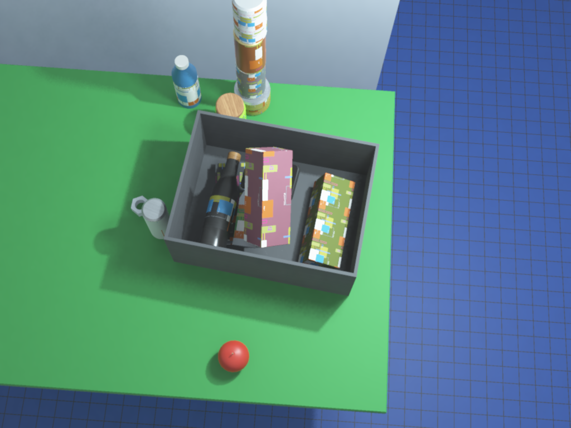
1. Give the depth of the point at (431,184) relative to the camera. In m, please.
Approx. 2.49 metres
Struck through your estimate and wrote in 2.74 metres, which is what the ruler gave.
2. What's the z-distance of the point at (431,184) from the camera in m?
2.74 metres
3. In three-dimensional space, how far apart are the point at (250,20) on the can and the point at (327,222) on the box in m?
Approx. 0.51 metres
